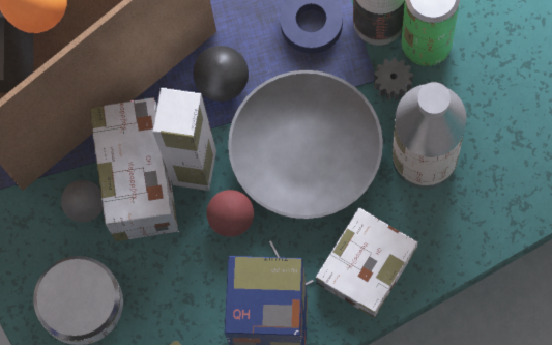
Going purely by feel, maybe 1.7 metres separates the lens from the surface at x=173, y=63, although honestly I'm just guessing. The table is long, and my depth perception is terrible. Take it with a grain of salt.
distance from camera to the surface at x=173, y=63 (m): 1.76
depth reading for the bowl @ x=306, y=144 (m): 1.73
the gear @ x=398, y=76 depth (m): 1.73
